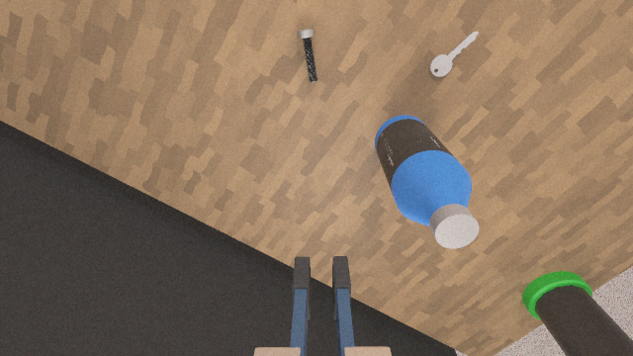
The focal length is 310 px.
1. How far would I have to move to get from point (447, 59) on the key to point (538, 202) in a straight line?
approximately 23.4 cm
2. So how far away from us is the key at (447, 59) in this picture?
approximately 32.8 cm
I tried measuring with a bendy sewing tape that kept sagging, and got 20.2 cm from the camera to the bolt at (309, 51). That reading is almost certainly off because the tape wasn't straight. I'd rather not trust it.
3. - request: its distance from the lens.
approximately 31.7 cm
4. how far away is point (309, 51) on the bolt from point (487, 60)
approximately 18.9 cm
